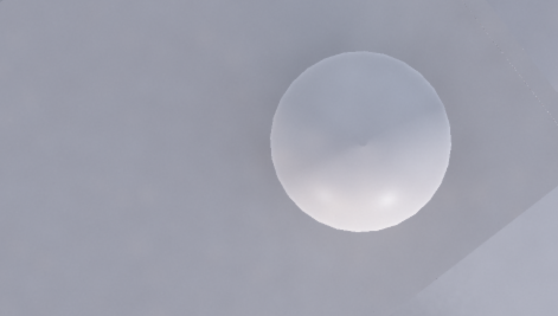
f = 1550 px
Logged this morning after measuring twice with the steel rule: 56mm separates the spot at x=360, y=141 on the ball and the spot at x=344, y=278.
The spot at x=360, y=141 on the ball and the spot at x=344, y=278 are 56mm apart.
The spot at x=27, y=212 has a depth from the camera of 399mm.
